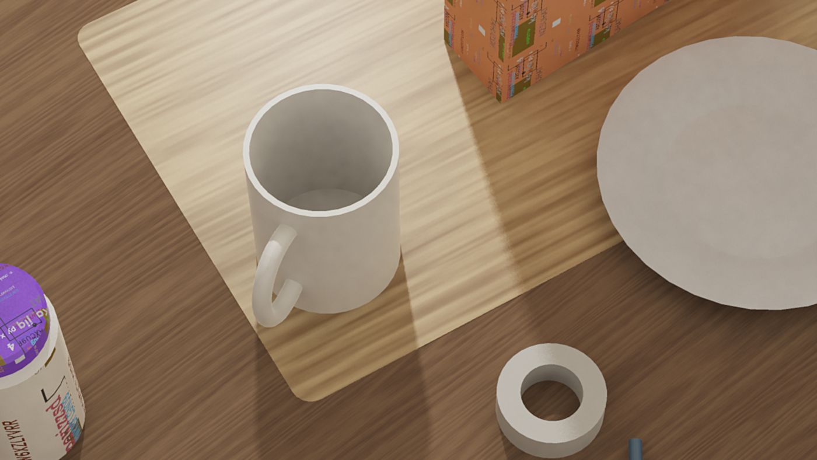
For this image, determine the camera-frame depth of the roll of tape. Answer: Depth: 110 cm.
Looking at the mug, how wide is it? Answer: Around 7.5 cm across.
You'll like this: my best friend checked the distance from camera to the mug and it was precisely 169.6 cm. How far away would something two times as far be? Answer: Going by the figure you gave, it's 339.2 cm.
